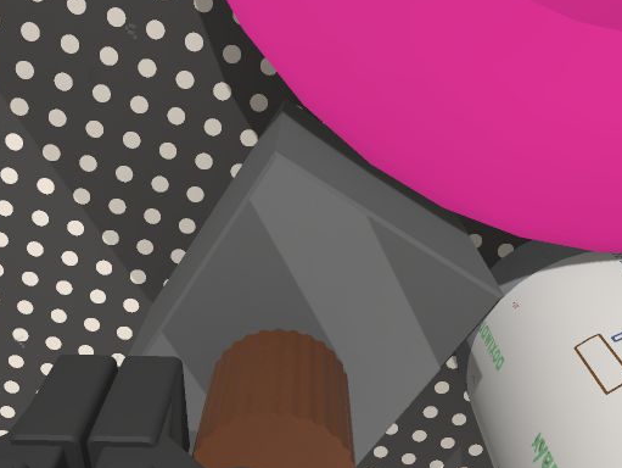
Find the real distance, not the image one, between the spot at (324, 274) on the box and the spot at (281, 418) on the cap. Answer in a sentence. The 3D distance between the spot at (324, 274) on the box and the spot at (281, 418) on the cap comes to 2.9 cm.
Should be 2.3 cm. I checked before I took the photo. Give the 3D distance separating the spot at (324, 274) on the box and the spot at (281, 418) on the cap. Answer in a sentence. The direct distance between the spot at (324, 274) on the box and the spot at (281, 418) on the cap works out to 2.3 cm.
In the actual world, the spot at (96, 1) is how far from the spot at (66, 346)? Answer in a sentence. The spot at (96, 1) and the spot at (66, 346) are 7.6 cm apart.
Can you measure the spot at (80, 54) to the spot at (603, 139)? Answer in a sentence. The straight-line distance between the spot at (80, 54) and the spot at (603, 139) is 9.9 cm.
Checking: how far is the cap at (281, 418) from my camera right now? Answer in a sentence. The camera is separated from the cap at (281, 418) by 8.1 cm.
